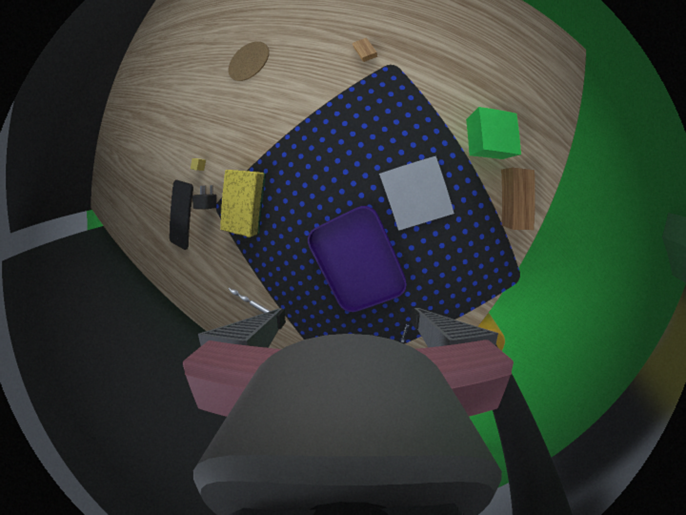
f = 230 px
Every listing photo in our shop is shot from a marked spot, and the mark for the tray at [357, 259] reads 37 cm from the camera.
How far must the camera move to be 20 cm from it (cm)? 17 cm
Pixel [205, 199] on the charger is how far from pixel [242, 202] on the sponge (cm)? 9 cm
